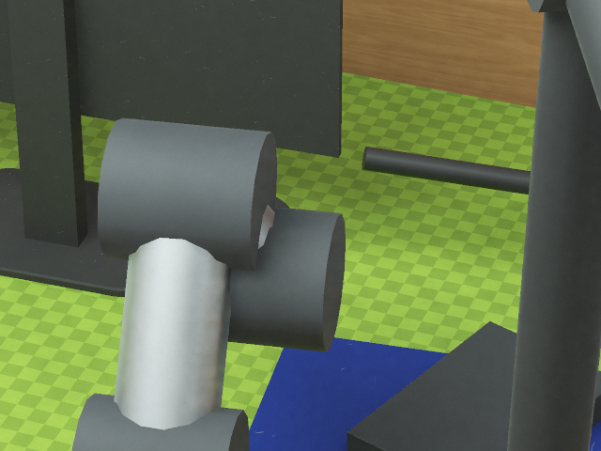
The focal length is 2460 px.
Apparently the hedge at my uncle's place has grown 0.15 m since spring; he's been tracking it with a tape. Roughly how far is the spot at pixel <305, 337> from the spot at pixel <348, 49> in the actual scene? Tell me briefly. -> approx 0.88 m
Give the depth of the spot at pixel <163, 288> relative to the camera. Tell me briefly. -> The depth is 1.77 m.
